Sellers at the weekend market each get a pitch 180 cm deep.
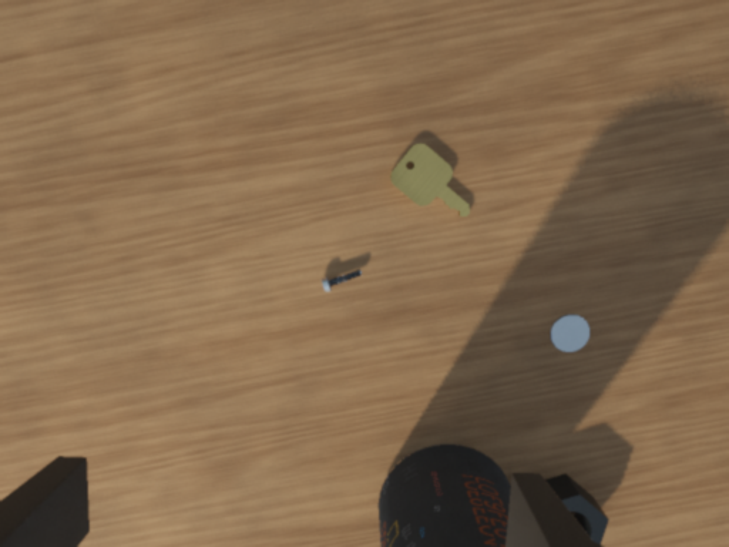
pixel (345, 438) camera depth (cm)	30.7
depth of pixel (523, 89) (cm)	27
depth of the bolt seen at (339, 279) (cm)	28.3
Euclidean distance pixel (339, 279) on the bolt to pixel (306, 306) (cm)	2.4
